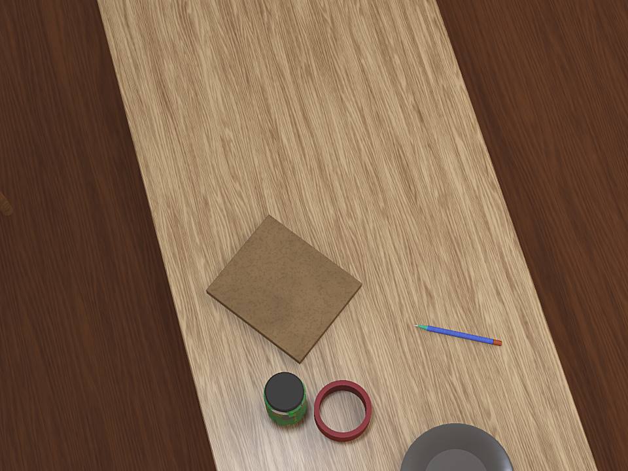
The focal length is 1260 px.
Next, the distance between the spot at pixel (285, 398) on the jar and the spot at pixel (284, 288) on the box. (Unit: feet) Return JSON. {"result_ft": 0.8}
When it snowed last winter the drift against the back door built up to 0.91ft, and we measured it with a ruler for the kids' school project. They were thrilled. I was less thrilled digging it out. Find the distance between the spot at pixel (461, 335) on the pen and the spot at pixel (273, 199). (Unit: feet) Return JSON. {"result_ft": 1.3}
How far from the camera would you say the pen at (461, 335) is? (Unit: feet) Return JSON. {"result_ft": 6.9}
